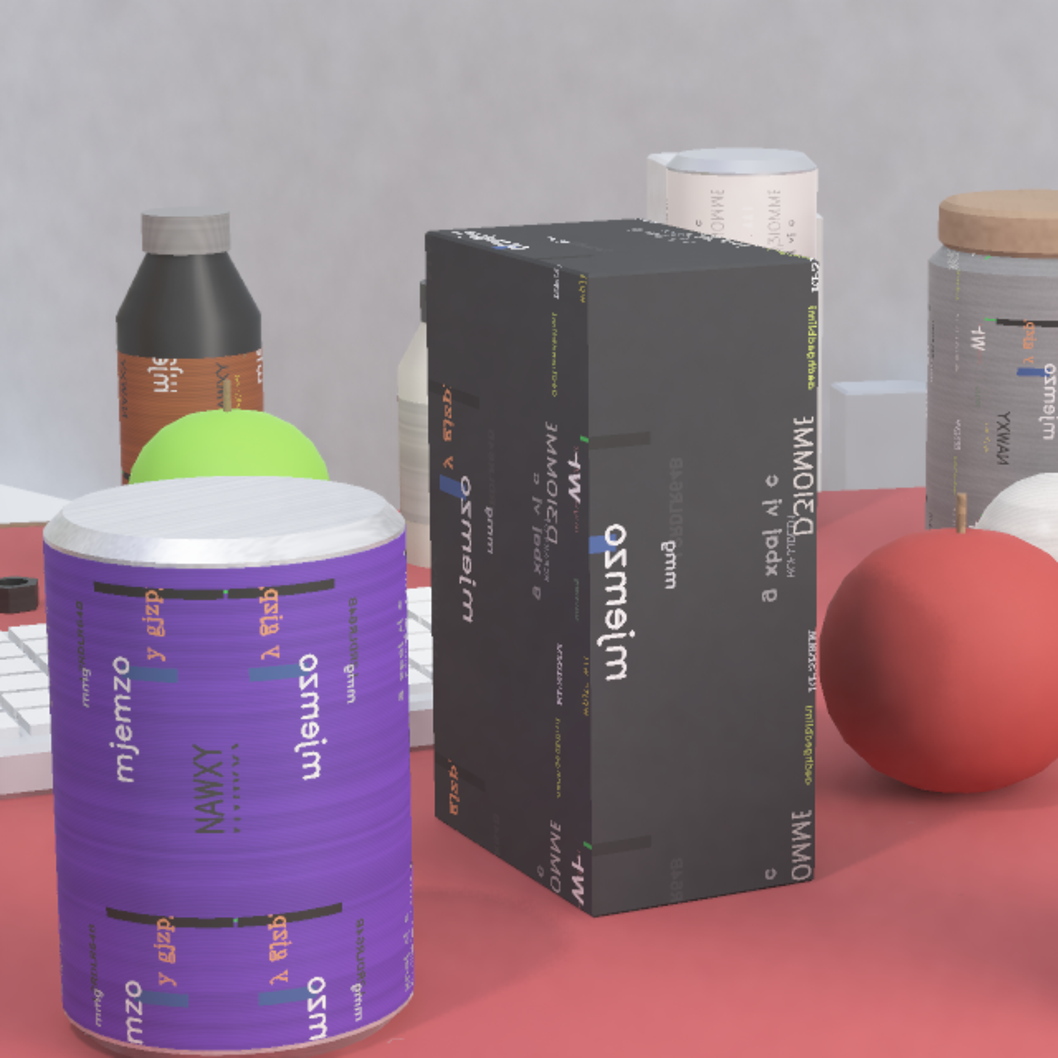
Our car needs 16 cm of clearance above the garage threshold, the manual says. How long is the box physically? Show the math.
Depth ≈ 81.1 cm
Opposite edges: (620, 220), (632, 910)
Size in the image = √((632 - 620)² + (910 - 220)²) = 690 px
Focal length ≈ 3390 px
True size = depth × size in the image / focal length = 81.1 × 690 / 3390 = 16.5 cm
